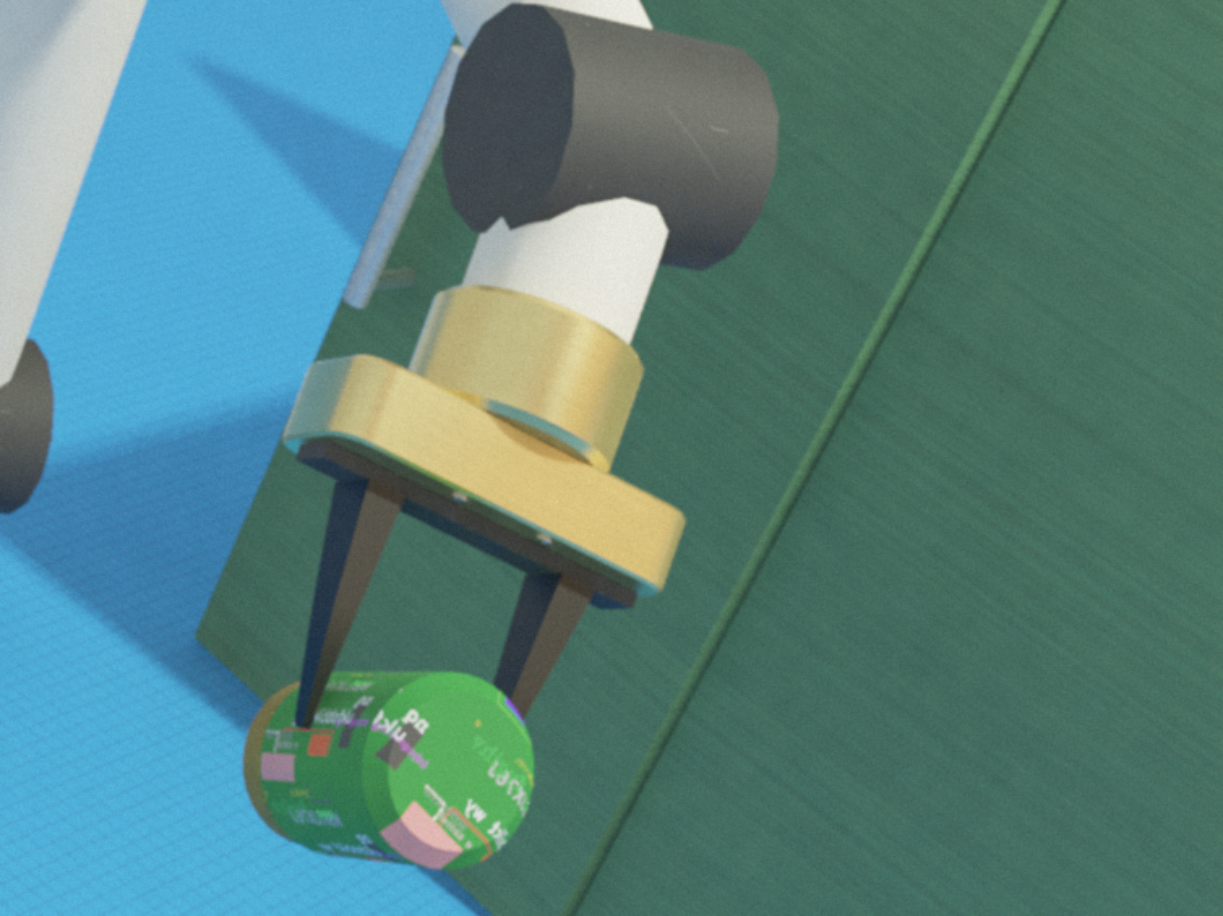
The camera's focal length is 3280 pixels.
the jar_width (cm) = 6
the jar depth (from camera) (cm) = 101.2
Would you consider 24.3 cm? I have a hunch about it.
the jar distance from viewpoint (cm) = 101.2
